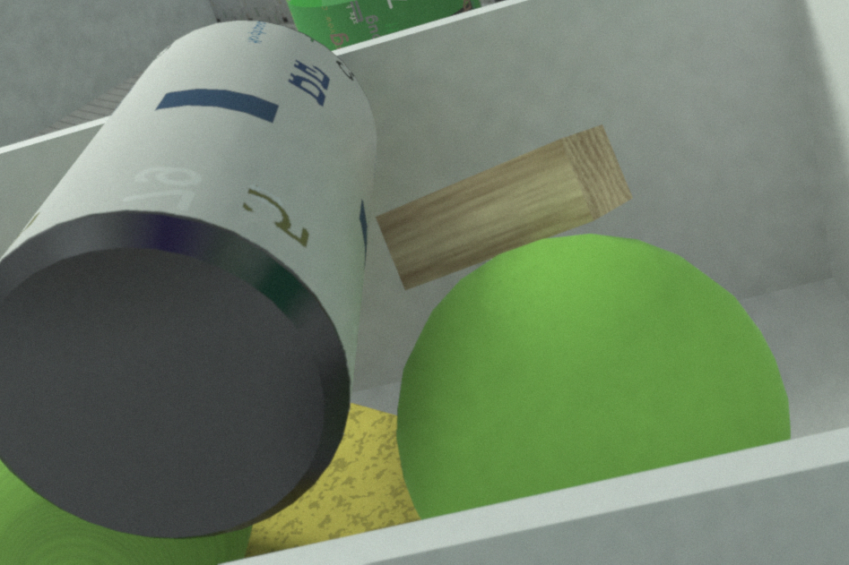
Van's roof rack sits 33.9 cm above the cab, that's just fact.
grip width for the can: 6.5 cm
